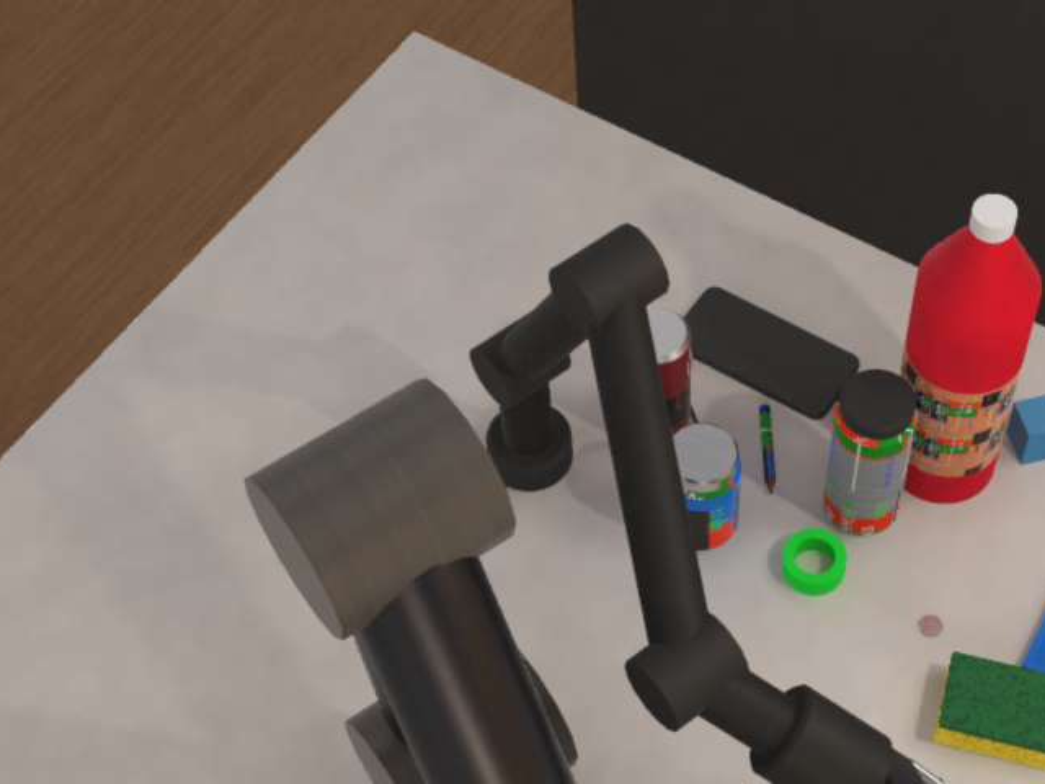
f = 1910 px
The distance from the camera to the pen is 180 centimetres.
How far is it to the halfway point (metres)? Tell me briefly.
That would be 0.9 m.
